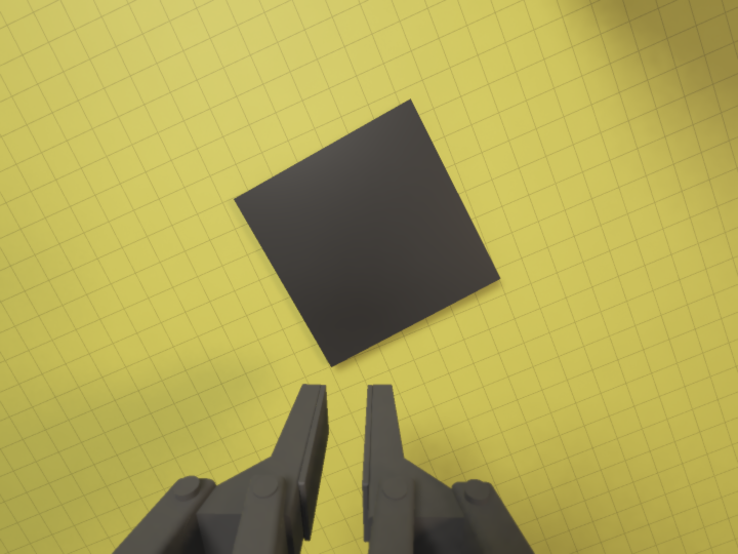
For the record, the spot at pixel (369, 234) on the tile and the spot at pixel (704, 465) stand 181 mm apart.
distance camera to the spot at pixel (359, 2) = 149 mm
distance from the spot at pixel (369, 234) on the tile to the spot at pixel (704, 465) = 181 mm
